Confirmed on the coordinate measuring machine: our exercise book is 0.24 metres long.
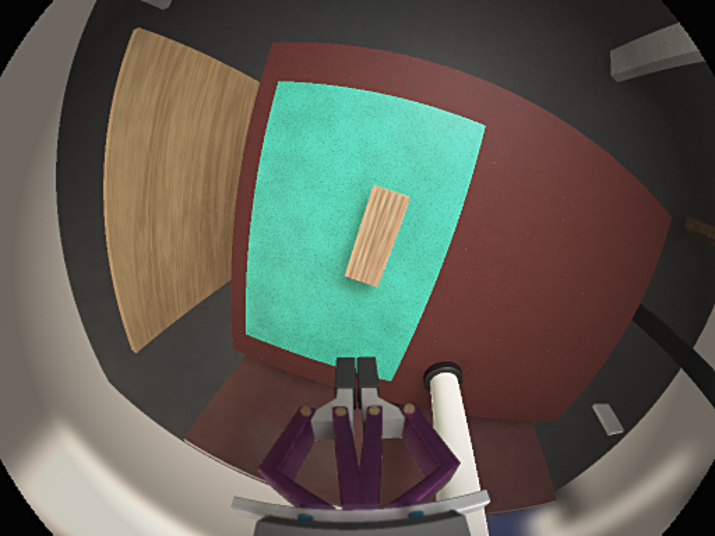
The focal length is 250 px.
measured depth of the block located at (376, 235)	0.38 metres
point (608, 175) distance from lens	0.3 metres
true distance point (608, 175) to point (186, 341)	2.56 metres
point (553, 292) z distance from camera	0.41 metres
